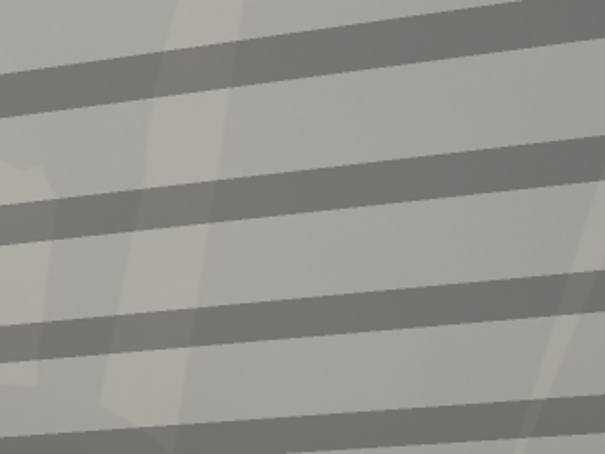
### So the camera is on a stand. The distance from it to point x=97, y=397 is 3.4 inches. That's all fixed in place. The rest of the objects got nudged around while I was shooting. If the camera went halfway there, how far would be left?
1.7 inches.

